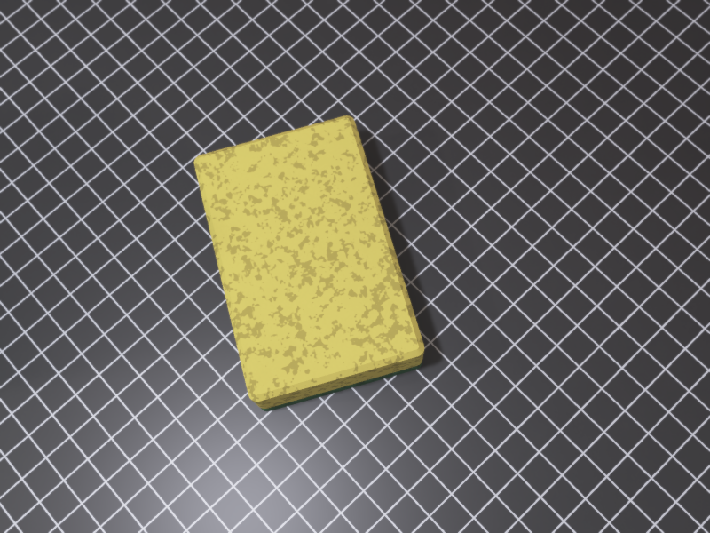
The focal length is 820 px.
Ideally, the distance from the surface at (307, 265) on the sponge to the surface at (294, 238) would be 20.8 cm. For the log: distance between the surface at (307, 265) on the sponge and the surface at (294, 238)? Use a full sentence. A string stretched from the surface at (307, 265) on the sponge to the surface at (294, 238) would measure 1.1 cm.
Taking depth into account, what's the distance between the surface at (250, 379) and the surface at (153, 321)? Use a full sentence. The Euclidean distance from the surface at (250, 379) to the surface at (153, 321) measures 5.8 cm.
